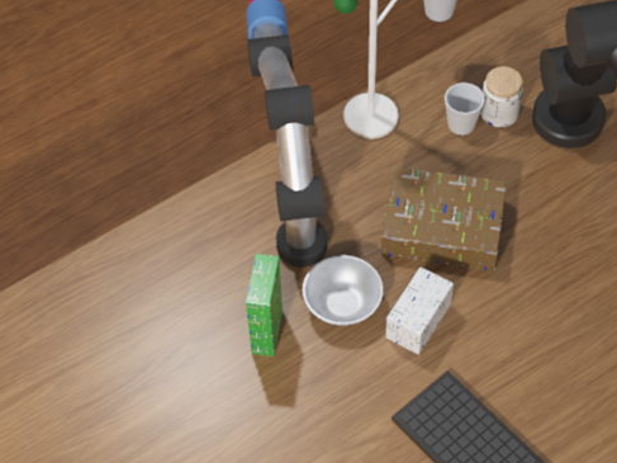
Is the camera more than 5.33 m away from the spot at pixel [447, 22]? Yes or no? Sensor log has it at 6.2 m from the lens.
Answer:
yes
